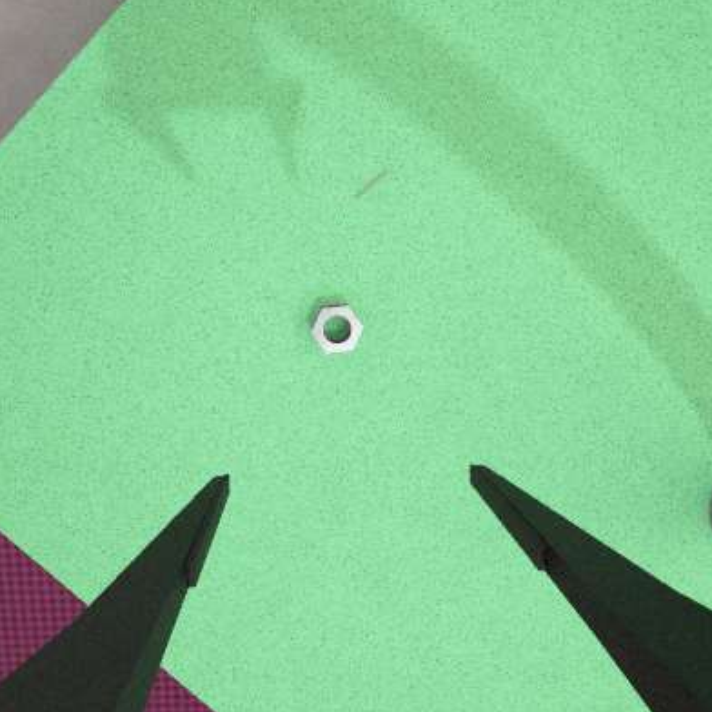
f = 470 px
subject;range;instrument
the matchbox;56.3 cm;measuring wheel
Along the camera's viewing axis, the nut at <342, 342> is 39.9 cm out.
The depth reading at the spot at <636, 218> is 41.9 cm.
